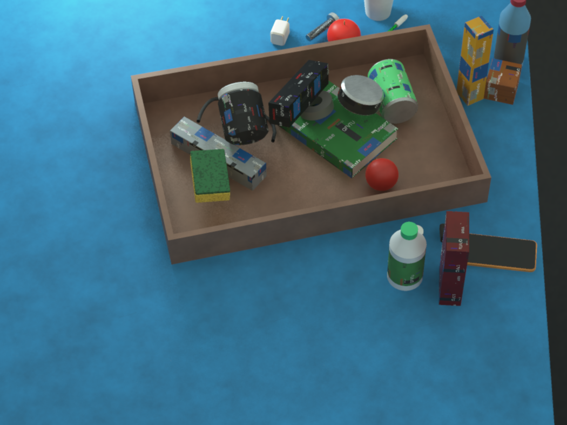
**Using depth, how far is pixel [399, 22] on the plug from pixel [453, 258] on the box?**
0.7 metres

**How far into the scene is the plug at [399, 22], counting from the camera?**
2.94 metres

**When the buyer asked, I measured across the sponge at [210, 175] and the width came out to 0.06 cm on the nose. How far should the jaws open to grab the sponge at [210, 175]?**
0.06 cm can't be right. It looks like about 0.06 metres.

